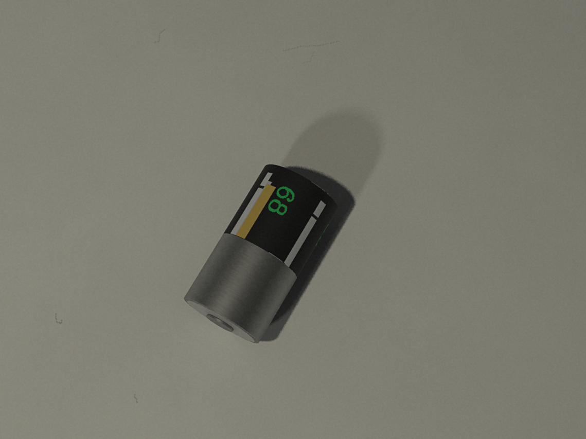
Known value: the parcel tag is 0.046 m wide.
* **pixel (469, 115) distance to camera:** 0.45 m
